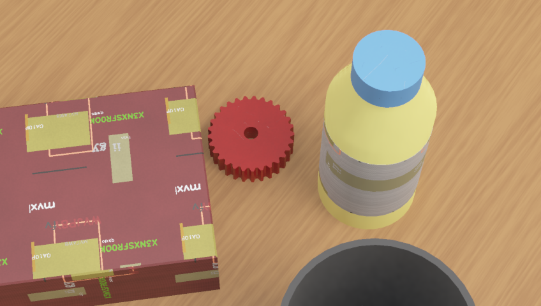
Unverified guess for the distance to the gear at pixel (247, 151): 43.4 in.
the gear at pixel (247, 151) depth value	22.3 in
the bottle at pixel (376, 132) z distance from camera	19.1 in
